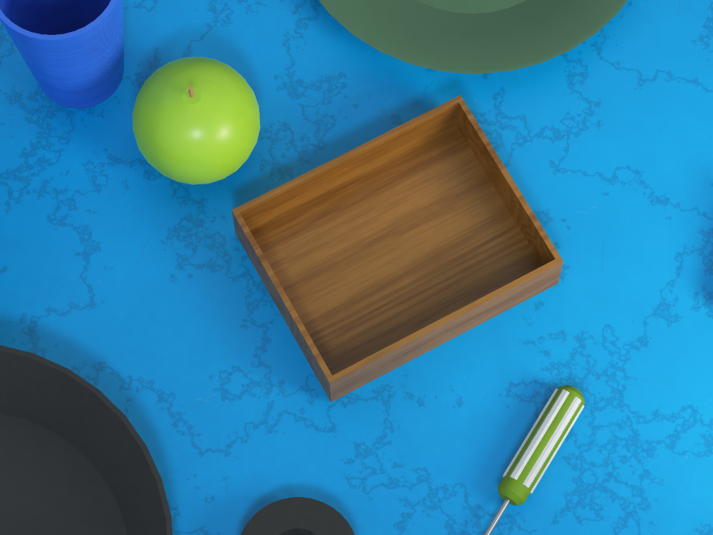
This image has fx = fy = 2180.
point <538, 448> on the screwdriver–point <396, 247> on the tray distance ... 0.147 meters
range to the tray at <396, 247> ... 1.256 meters
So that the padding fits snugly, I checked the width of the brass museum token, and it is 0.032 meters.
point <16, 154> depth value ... 1.281 meters
